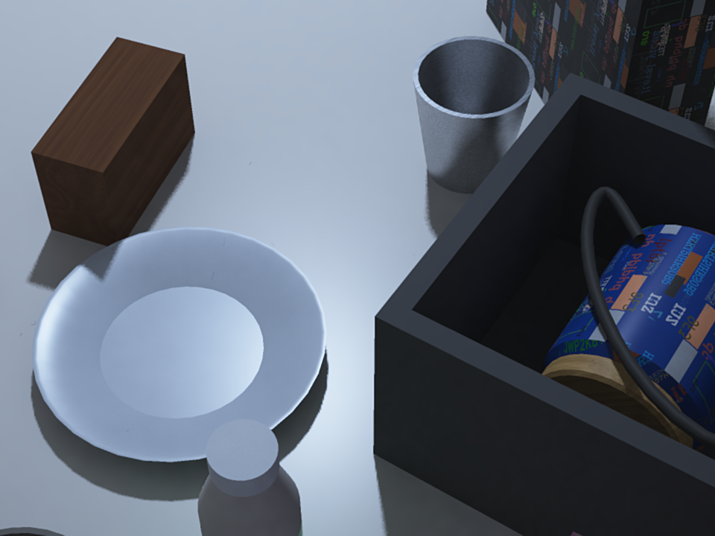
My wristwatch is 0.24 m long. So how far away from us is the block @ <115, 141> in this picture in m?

0.793

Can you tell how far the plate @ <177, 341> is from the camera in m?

0.779

